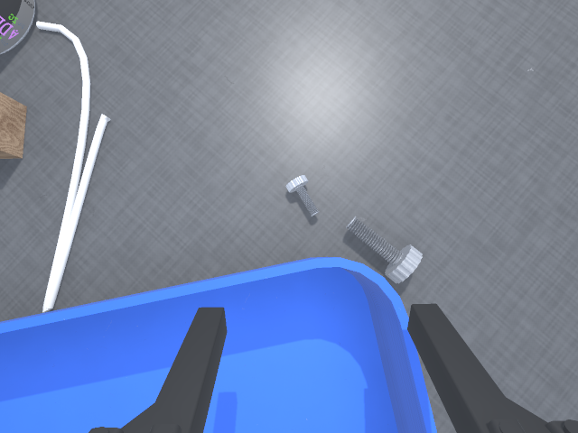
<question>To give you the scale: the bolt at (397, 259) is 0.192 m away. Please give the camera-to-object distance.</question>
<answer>0.192 m</answer>
